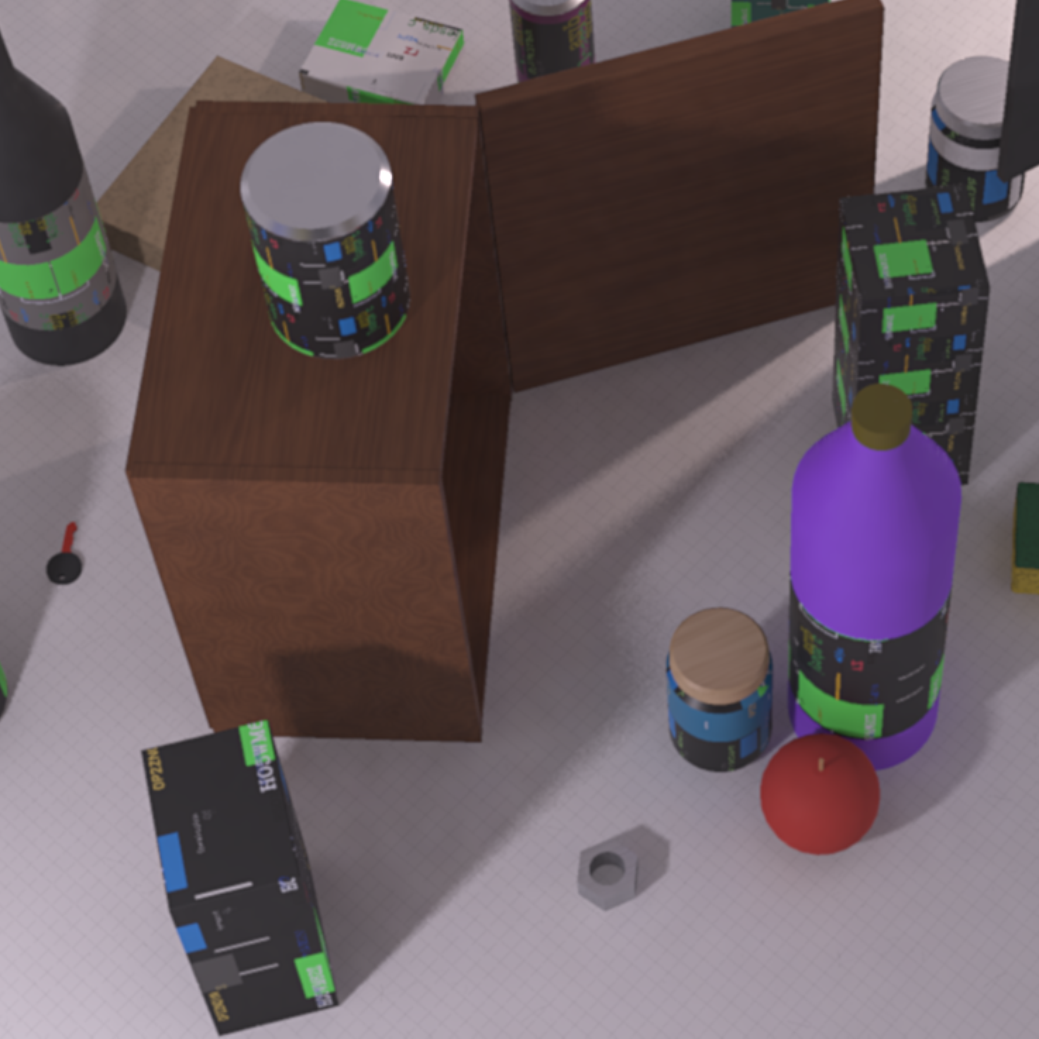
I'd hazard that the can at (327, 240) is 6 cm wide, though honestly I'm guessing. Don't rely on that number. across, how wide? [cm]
7 cm
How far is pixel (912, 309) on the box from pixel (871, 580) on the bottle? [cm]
19 cm
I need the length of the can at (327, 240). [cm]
13 cm
